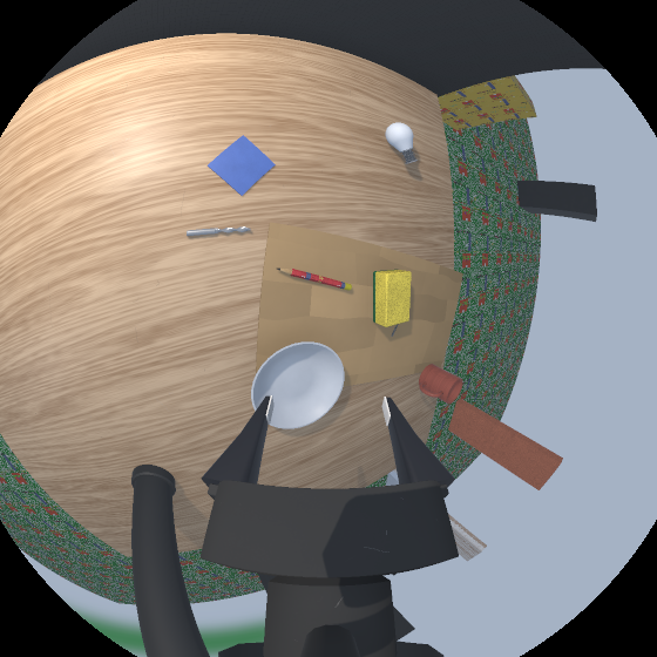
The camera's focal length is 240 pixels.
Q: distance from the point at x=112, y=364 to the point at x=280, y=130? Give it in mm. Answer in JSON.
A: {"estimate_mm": 408}
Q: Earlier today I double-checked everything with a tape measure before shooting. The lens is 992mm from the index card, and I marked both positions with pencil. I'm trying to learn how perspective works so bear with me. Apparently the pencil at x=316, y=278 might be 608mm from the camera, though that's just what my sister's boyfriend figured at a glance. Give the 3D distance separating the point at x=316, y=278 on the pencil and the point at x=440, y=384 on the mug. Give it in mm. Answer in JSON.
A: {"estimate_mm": 387}
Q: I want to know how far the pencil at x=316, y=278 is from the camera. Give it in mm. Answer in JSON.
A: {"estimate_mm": 337}
